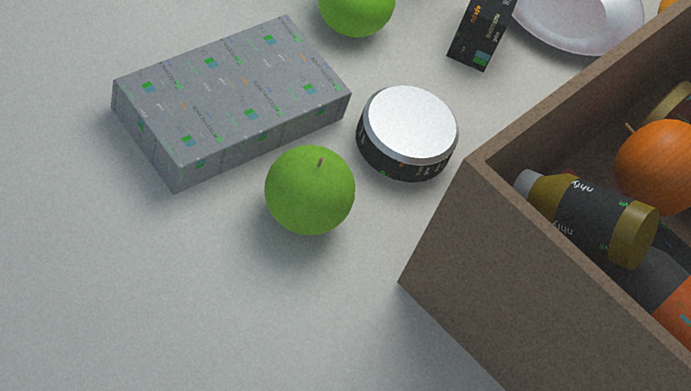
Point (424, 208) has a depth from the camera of 93.4 centimetres.
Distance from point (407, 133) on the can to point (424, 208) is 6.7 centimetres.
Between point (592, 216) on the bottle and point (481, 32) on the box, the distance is 30.6 centimetres.
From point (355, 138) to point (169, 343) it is 26.2 centimetres.
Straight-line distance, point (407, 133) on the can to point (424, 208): 6.7 centimetres.
